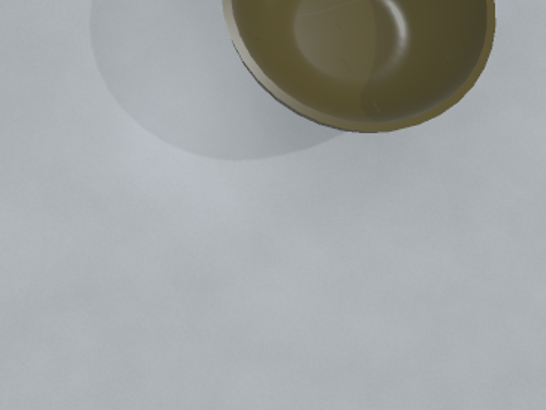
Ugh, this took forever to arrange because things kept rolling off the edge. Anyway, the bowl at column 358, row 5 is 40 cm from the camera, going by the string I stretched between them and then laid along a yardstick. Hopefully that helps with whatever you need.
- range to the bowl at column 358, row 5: 40 cm
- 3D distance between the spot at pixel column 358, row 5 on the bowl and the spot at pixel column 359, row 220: 9 cm
